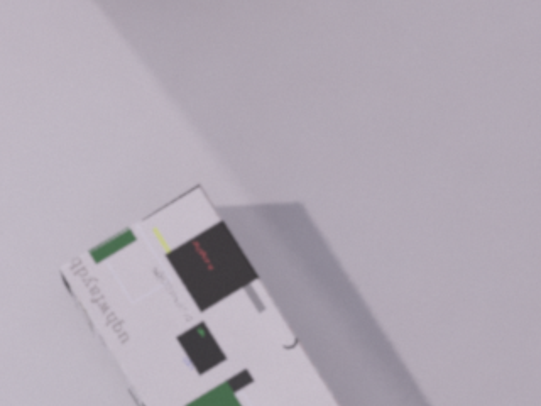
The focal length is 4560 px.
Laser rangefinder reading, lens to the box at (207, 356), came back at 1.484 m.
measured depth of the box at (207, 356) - 1.484 m.
